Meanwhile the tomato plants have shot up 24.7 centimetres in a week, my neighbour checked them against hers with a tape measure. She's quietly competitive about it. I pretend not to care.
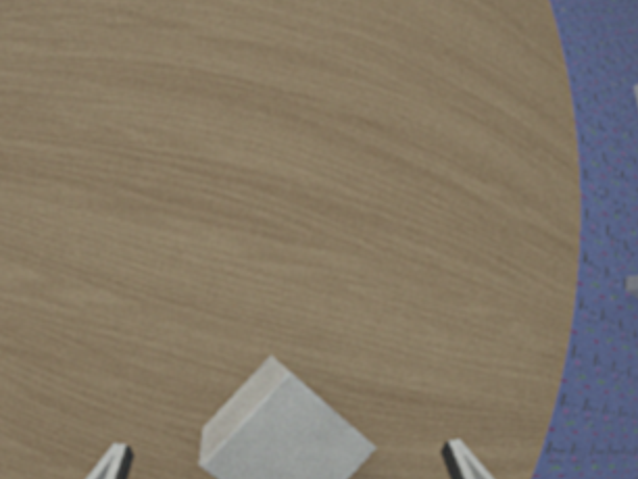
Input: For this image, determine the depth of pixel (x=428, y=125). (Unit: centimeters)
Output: About 24.3 centimetres.
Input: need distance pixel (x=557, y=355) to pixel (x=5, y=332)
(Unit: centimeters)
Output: About 38.3 centimetres.
